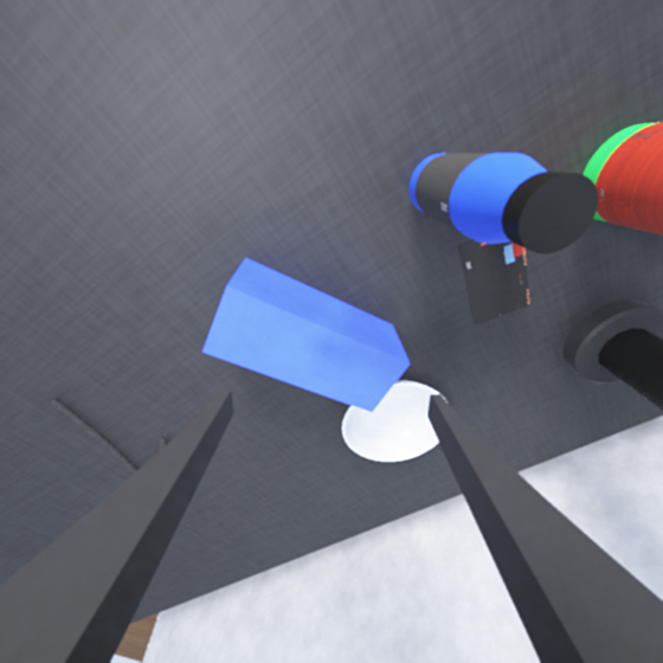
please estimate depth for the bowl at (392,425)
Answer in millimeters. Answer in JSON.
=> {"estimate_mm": 365}
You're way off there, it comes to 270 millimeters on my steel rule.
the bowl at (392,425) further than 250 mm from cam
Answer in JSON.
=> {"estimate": true}
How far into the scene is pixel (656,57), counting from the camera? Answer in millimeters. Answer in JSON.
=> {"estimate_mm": 152}
